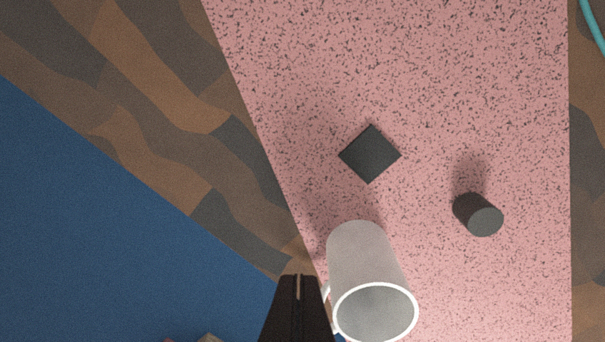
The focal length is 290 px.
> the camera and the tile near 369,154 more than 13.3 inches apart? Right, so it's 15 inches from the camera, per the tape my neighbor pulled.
yes
